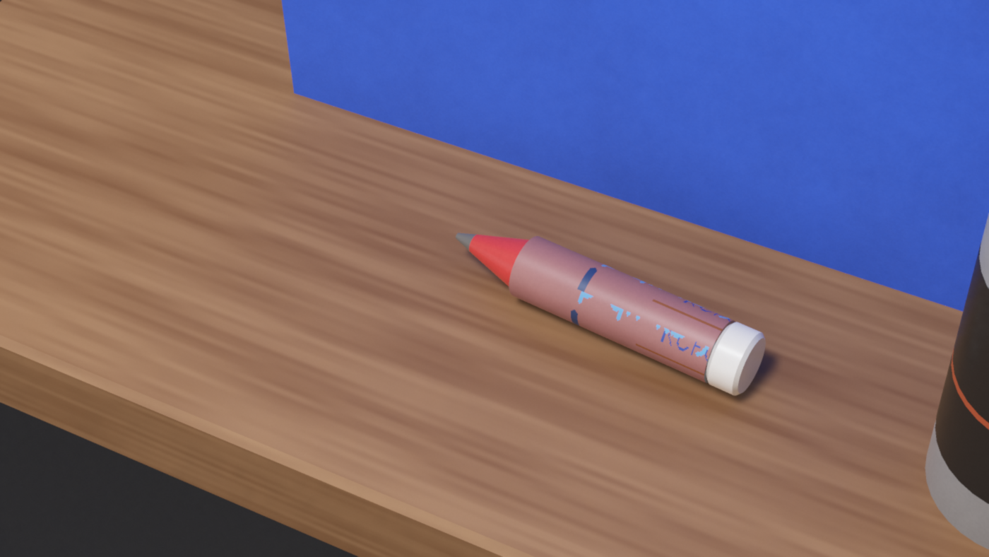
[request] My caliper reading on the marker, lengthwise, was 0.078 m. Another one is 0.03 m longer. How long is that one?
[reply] 0.108 m
